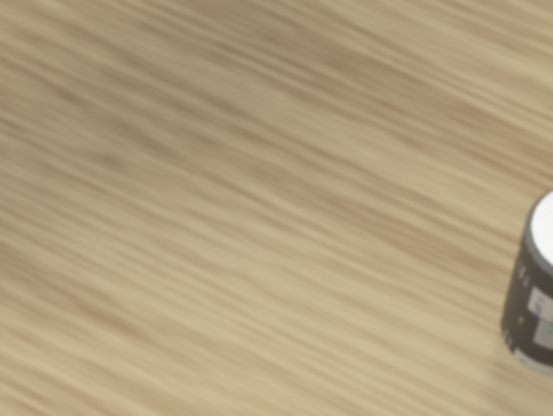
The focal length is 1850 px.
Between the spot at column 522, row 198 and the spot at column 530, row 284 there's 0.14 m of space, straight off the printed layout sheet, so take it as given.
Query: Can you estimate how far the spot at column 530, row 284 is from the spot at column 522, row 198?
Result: The stated value is 0.14 m.
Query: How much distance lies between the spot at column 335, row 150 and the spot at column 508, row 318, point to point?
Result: It comes to 0.164 m.
